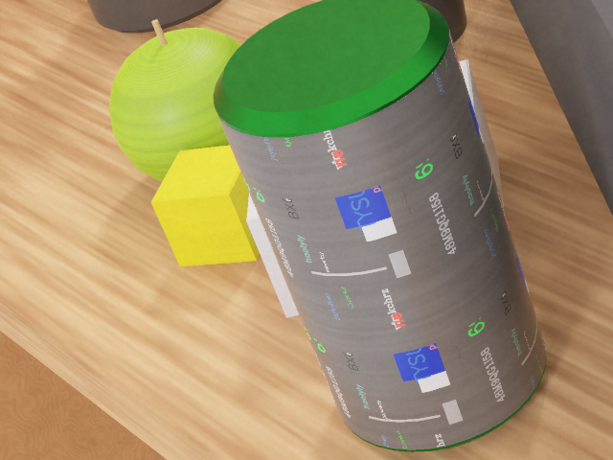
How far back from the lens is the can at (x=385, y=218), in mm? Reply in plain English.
Approximately 426 millimetres.
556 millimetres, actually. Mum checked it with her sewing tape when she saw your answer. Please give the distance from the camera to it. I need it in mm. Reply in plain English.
556 millimetres from the camera.
